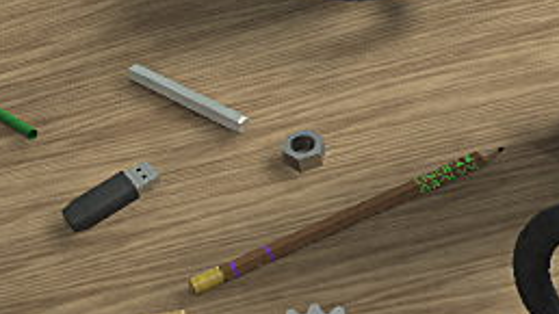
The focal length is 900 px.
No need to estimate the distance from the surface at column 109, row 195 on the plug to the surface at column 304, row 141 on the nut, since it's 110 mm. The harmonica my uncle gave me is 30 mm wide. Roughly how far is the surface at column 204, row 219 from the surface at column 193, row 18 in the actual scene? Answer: Around 177 mm
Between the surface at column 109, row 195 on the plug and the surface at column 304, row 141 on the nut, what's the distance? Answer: 110 mm
